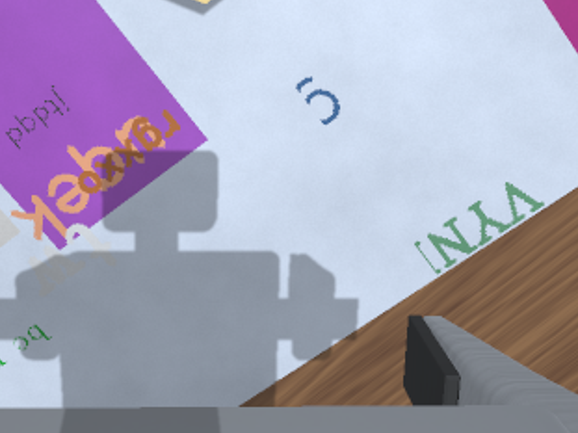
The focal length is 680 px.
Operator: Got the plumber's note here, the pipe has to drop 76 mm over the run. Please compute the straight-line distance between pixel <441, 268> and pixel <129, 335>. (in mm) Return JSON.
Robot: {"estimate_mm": 128}
